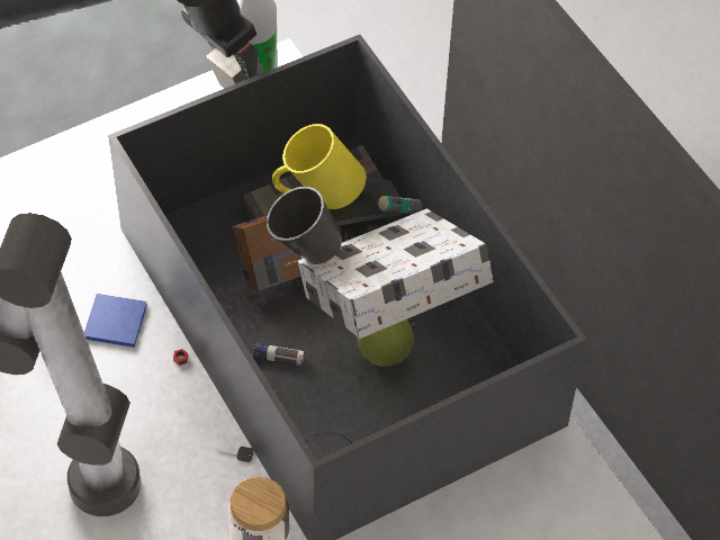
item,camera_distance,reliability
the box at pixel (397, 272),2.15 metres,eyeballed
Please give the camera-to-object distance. 2.52 metres
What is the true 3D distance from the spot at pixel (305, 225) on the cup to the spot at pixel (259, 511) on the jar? 0.43 metres
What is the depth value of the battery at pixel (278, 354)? 2.67 metres
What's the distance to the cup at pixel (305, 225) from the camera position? 2.61 metres
